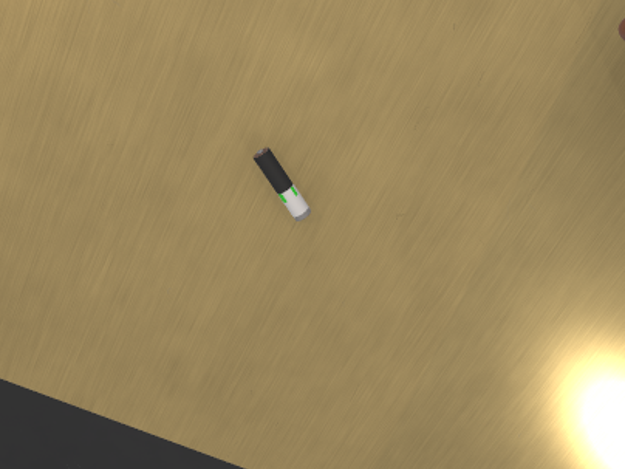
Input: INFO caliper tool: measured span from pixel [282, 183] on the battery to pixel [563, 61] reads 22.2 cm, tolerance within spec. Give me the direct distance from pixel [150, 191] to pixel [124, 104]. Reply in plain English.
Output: It comes to 6.9 cm.
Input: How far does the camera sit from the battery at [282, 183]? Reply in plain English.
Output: Depth: 49.5 cm.
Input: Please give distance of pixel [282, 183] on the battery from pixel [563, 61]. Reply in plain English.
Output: It's 22.2 cm, as stated.
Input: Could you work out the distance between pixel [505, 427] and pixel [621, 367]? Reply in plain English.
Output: It comes to 11.5 cm.
